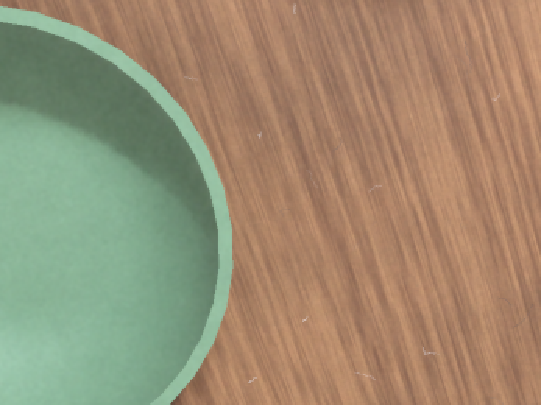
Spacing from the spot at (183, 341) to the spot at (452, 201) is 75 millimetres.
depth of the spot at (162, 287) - 195 millimetres
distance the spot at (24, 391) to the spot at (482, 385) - 117 millimetres
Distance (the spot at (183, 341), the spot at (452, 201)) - 75 millimetres
